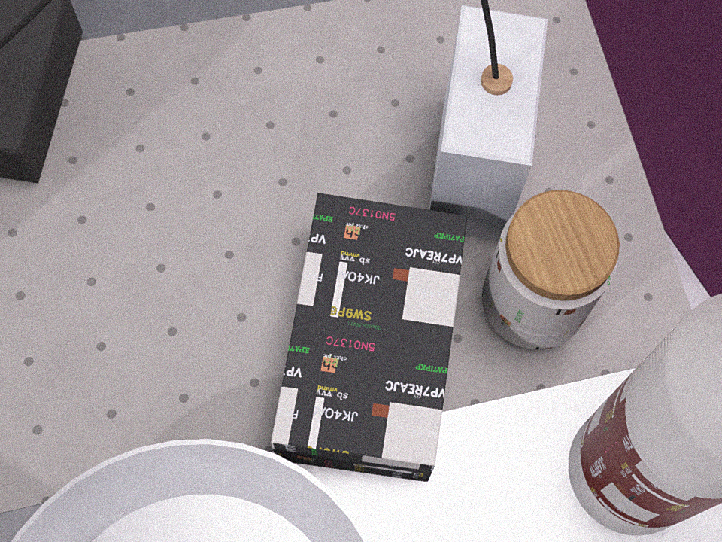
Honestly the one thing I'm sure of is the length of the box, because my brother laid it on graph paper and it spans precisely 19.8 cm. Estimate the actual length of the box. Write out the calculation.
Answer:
Actual size ≈ 19.8 cm (as stated)
So the length is 19.8 cm.
